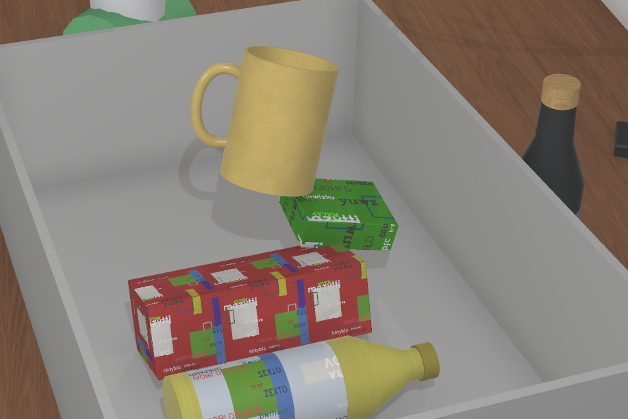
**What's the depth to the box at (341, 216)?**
about 1187 mm

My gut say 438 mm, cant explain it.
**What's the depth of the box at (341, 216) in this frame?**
about 1187 mm

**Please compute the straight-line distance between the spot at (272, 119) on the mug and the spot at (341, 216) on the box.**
about 113 mm

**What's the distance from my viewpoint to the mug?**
about 1142 mm

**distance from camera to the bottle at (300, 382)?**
about 1044 mm

